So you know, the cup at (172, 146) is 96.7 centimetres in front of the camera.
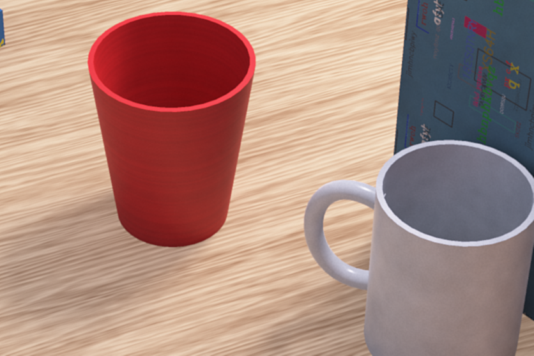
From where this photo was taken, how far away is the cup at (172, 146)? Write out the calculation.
Depth ≈ 96.7 cm (your figure)
No estimate is needed, so the answer is 96.7 cm.
